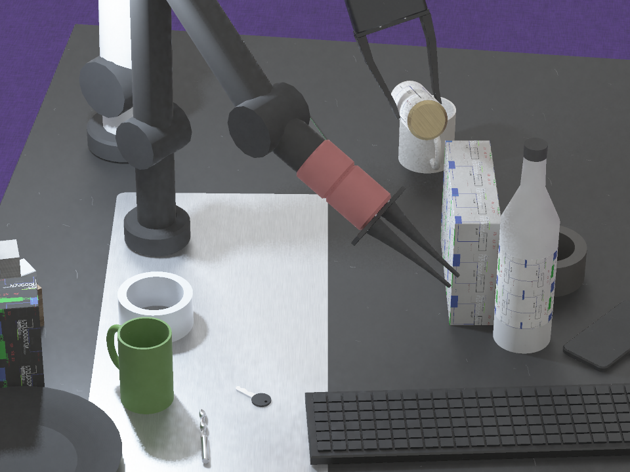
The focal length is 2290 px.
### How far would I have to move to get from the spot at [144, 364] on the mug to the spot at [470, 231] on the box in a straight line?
They're about 1.5 ft apart.

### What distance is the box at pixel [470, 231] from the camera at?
9.8 ft or so.

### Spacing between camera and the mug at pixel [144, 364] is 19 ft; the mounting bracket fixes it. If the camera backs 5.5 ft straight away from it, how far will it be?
That comes to 24.5 ft.

